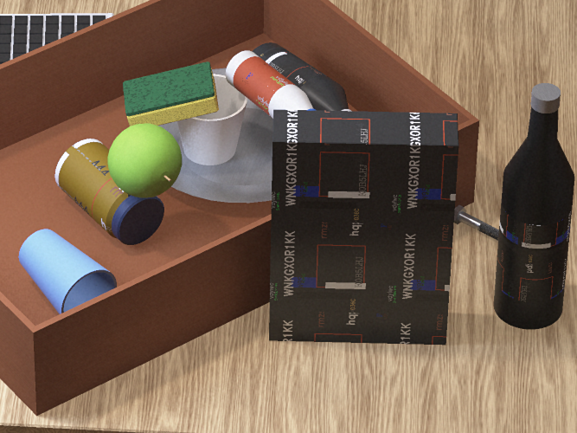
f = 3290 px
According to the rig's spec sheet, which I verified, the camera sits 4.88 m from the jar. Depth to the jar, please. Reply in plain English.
It's 4.88 m away.
